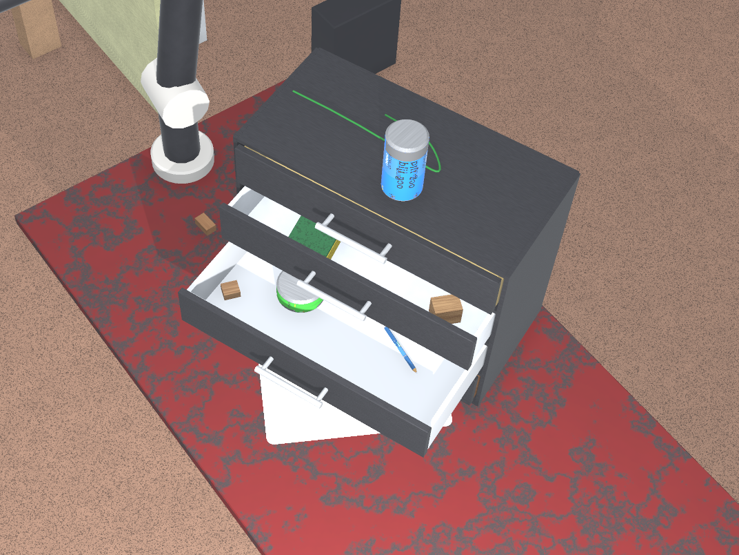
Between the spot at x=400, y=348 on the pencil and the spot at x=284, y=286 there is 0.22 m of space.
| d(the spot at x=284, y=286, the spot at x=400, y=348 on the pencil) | 0.22 m |
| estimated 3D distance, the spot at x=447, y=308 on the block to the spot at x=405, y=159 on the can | 0.27 m |
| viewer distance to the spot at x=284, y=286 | 2.01 m |
